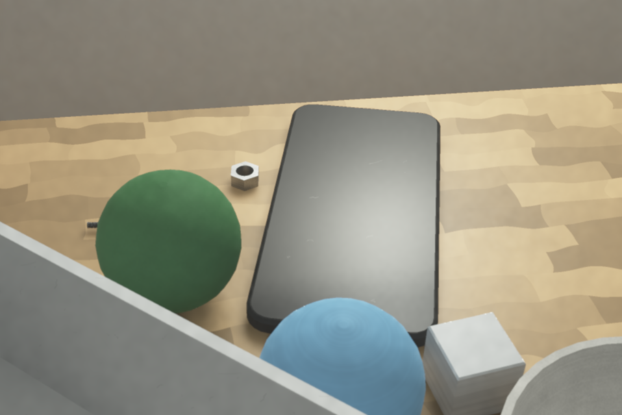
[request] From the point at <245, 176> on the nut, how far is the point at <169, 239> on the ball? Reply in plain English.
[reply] Straight-line distance, the point at <245, 176> on the nut to the point at <169, 239> on the ball: 102 millimeters.
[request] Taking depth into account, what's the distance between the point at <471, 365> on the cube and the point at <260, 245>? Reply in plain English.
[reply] Measured in 3D, the distance from the point at <471, 365> on the cube to the point at <260, 245> is 114 millimeters.
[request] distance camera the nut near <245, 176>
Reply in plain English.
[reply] The nut near <245, 176> is at a depth of 421 millimeters.
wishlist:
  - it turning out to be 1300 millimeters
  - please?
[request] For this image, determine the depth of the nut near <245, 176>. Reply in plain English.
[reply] The depth of the nut near <245, 176> is 421 millimeters.
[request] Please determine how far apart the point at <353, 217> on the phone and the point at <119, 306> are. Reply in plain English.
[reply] Measured point to point, the point at <353, 217> on the phone and the point at <119, 306> are 154 millimeters apart.
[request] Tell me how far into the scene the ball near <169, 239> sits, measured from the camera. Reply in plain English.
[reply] The camera is separated from the ball near <169, 239> by 325 millimeters.
